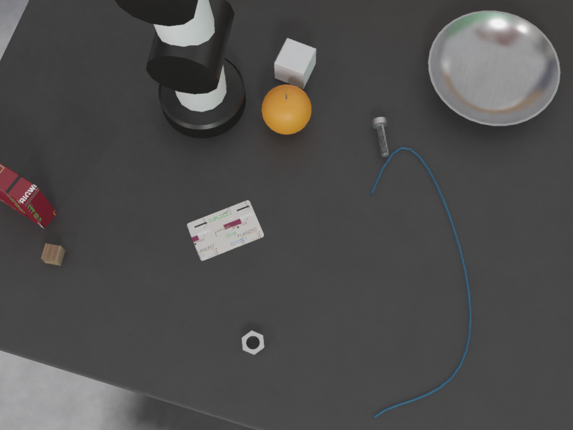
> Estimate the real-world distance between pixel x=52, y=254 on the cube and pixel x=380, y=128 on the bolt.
Just about 44.7 centimeters.
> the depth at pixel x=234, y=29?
Close to 119.4 centimeters.
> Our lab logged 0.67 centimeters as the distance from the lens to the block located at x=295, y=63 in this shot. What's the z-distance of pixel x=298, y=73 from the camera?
Looks like 112.4 centimeters.
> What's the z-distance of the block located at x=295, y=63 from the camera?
It looks closer to 112.6 centimeters, so I'd double-check that 0.67 centimeters.
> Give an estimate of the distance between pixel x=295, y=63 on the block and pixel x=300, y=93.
The distance is about 5.2 centimeters.
